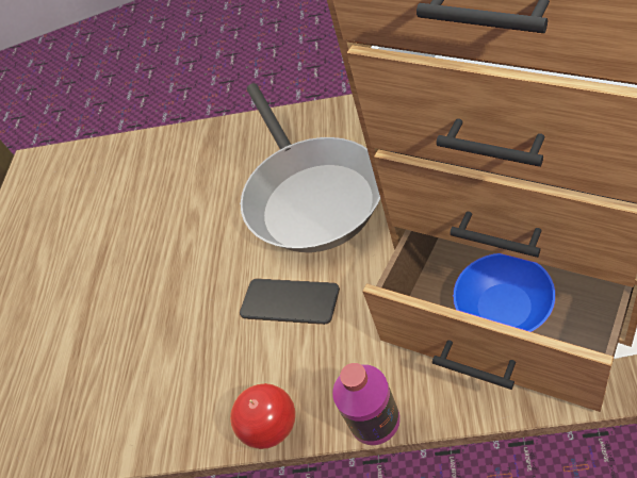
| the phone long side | 142 mm. |
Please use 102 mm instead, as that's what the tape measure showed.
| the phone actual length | 102 mm. |
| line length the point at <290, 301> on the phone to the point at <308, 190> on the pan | 164 mm. |
